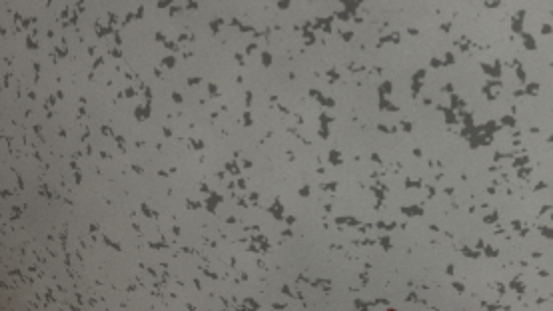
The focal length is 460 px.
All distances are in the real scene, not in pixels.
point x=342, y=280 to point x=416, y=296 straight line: 2 cm
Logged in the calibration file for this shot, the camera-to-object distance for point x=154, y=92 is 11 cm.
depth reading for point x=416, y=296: 11 cm
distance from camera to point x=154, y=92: 11 cm
